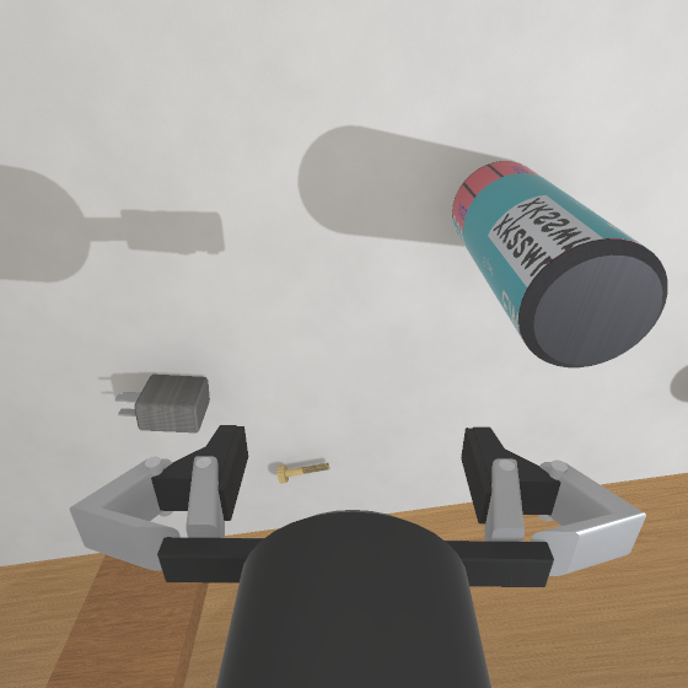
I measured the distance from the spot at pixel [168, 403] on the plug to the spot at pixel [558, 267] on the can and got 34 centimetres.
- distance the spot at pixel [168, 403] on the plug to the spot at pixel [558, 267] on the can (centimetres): 34
